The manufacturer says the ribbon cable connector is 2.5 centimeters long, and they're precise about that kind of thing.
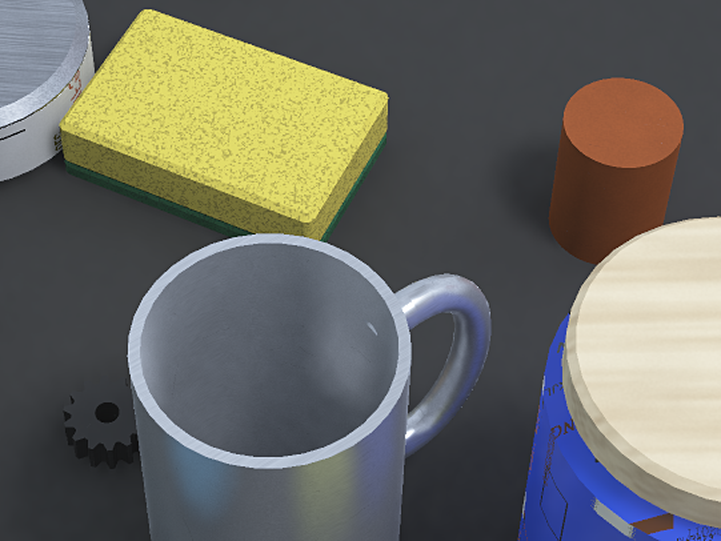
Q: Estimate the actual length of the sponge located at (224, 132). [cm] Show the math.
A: Distance from the camera ≈ 66.1 cm
Opposite edges: (87, 86), (361, 183)
Span in the image = √((361 - 87)² + (183 - 86)²) = 291 px
Focal length ≈ 2050 px
True span = distance from the camera × span in the image / focal length = 66.1 × 291 / 2050 = 9.4 cm
